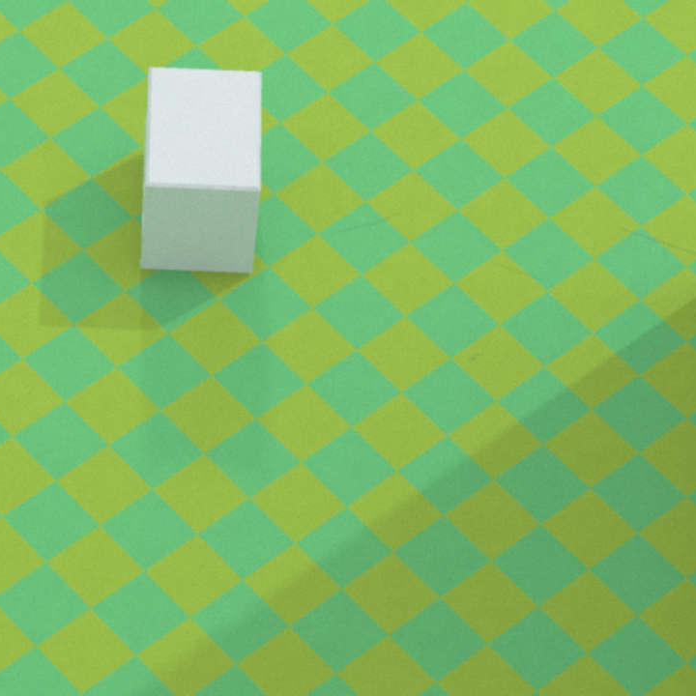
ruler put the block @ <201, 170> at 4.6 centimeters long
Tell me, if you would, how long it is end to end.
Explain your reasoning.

True size ≈ 4.6 cm (from the question)
So the length is 4.6 cm.
